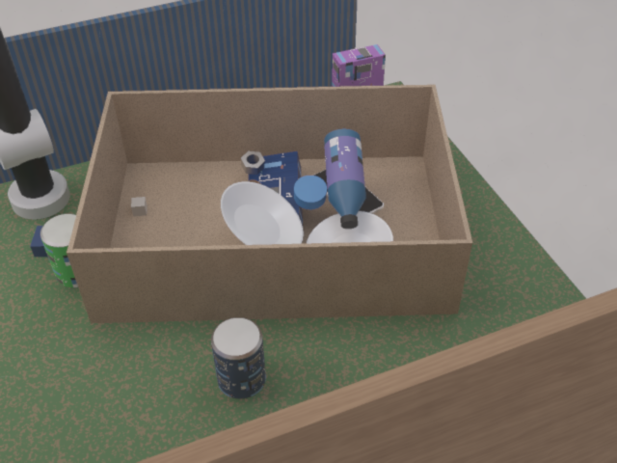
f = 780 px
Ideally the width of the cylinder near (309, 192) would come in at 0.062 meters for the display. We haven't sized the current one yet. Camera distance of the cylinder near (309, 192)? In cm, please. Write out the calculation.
Physical size ~ 5.6 cm
Endpoints: (294, 192), (326, 192)
Size in the image = 326 - 294 = 32 px
Depth = focal length * physical size / size in the image = 780 * 5.6 / 32 = 136.5 cm
